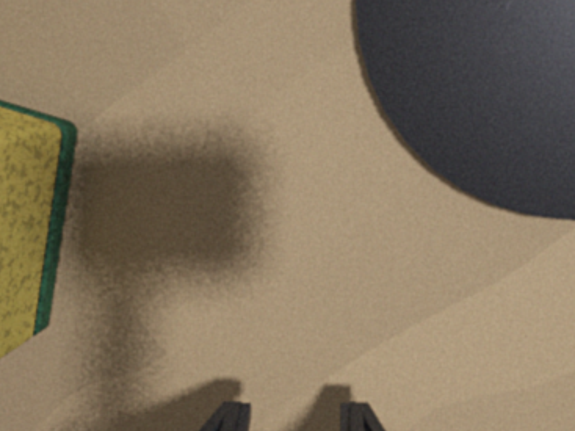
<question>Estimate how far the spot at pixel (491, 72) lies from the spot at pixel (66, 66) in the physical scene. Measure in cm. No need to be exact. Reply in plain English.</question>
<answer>About 11 cm.</answer>
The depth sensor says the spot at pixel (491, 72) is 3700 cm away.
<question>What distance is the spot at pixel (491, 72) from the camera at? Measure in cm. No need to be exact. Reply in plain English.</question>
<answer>Roughly 12 cm. The 3700 cm figure must have the wrong number or unit.</answer>
